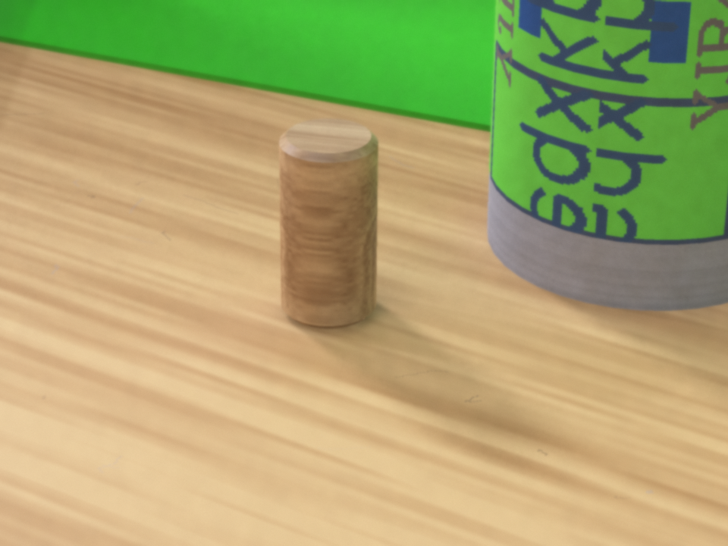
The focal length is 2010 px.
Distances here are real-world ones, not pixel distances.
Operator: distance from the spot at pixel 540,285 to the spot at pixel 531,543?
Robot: roughly 90 millimetres
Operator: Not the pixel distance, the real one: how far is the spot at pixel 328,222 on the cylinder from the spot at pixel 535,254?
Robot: roughly 50 millimetres
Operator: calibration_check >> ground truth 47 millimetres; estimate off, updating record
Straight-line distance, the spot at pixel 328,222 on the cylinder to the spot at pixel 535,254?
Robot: 47 millimetres
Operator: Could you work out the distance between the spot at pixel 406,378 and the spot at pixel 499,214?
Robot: roughly 52 millimetres
